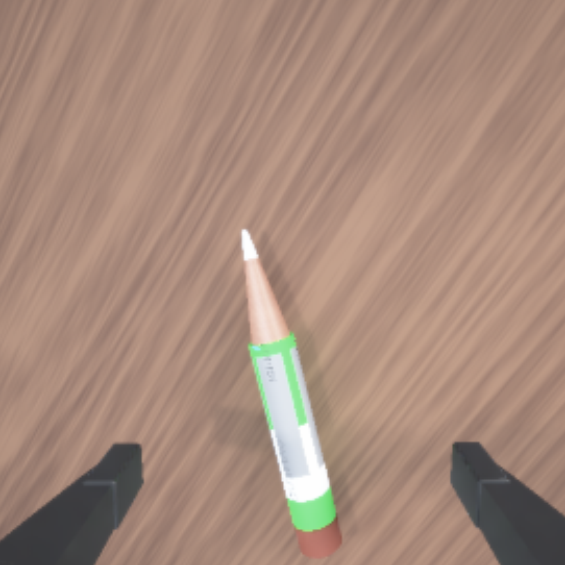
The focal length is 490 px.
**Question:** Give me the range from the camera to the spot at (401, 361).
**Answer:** 170 mm

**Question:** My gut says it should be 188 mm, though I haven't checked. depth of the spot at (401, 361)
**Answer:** 170 mm

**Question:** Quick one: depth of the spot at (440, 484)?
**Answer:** 173 mm

